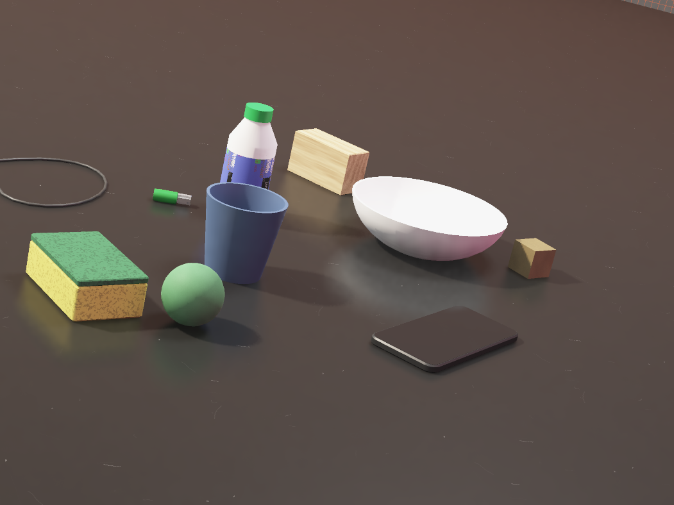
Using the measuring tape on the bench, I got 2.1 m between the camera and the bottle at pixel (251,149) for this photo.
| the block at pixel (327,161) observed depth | 2.36 m. |
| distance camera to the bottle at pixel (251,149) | 2.1 m. |
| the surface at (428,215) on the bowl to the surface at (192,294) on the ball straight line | 0.65 m. |
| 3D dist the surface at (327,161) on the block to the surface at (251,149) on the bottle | 0.28 m. |
